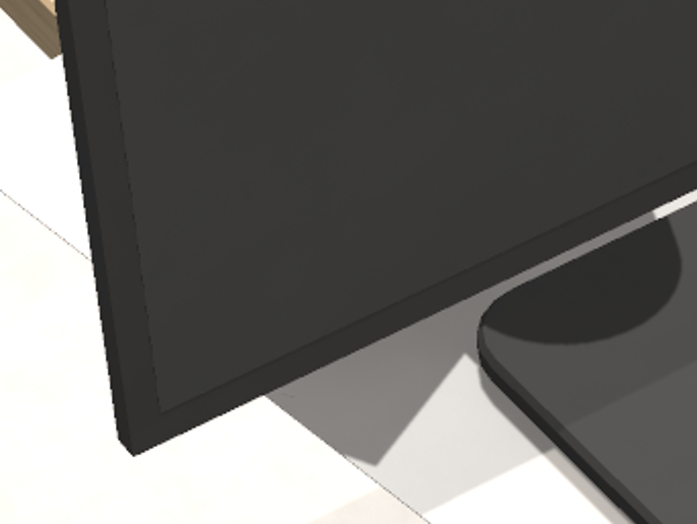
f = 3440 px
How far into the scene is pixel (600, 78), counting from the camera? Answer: approx. 90 cm
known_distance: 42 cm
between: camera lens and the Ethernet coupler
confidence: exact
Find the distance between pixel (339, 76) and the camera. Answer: approx. 85 cm
